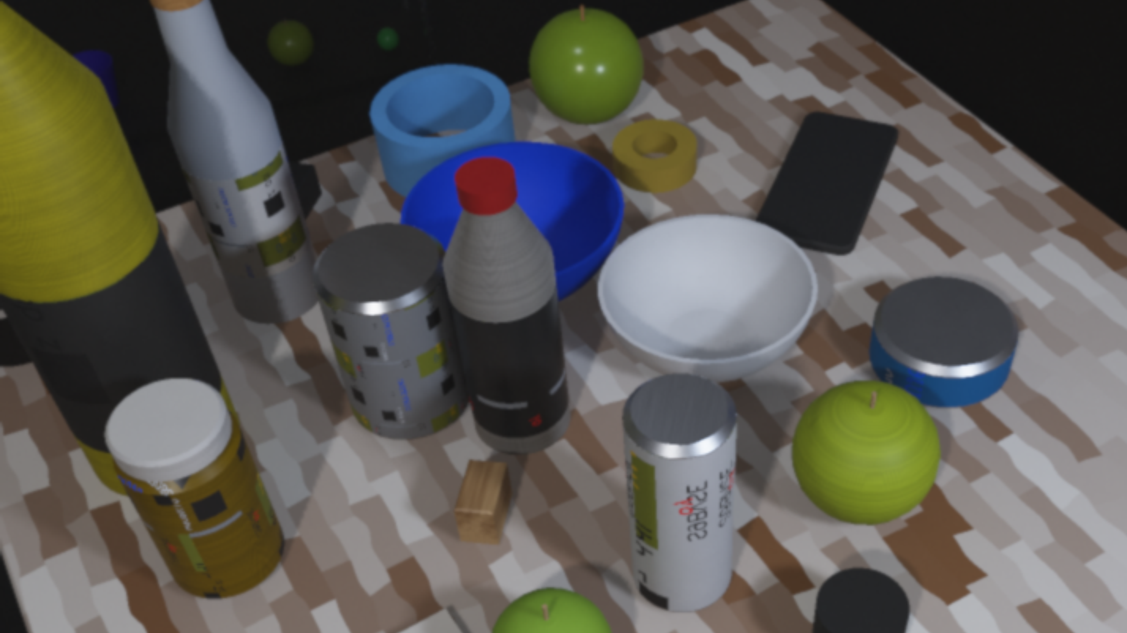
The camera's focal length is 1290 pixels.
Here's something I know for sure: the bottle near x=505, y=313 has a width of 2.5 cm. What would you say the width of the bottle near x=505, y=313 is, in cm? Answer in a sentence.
The stated value is 2.5 cm.
